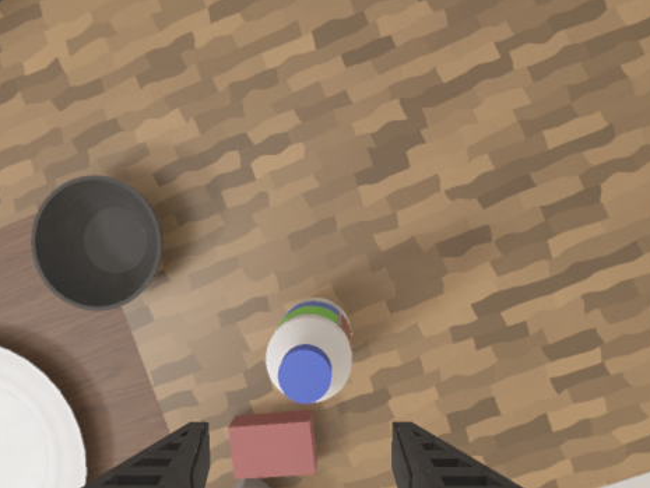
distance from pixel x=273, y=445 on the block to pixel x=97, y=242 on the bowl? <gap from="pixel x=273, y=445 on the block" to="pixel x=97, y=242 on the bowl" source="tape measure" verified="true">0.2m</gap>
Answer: 0.2m
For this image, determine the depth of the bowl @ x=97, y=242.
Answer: 0.411m
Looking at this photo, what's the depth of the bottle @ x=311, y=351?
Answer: 0.306m
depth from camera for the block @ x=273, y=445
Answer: 0.398m
